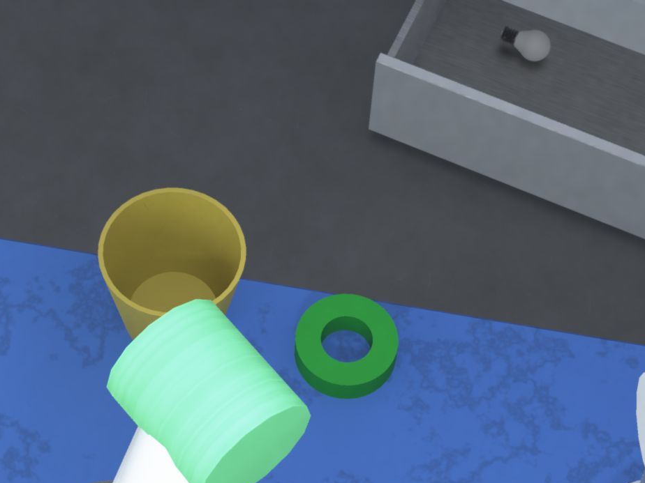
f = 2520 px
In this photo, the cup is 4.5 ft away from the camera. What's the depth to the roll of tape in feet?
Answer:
The depth is 4.5 ft.
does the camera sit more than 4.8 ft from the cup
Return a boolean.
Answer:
false
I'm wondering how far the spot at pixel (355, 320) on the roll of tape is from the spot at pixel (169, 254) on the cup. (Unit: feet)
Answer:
I get 0.4 ft.
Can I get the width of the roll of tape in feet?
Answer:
0.2 ft
